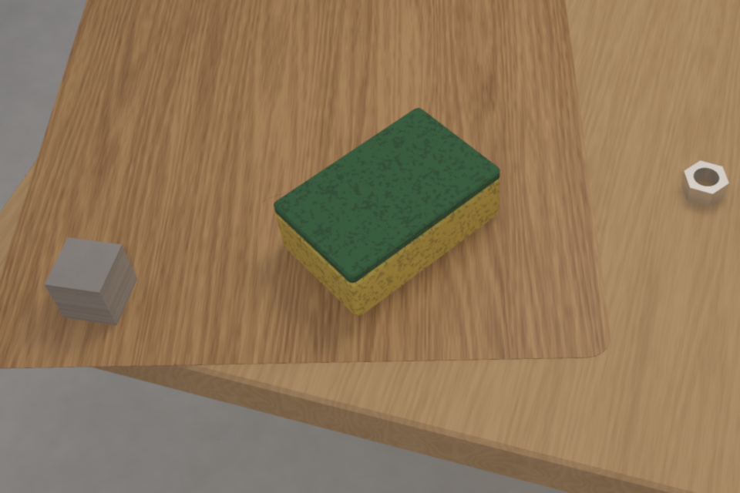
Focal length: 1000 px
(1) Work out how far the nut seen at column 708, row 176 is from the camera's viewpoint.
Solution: It's about 50.7 cm away.
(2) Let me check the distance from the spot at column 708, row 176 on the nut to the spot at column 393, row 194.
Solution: About 16.3 cm.
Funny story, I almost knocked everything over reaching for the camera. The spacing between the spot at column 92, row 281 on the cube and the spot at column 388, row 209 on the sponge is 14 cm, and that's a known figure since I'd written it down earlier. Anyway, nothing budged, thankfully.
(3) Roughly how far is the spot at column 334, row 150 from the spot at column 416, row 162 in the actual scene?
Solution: It comes to 6.9 cm.
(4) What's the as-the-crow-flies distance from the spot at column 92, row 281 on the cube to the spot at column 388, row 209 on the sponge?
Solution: Straight line: 14 cm.
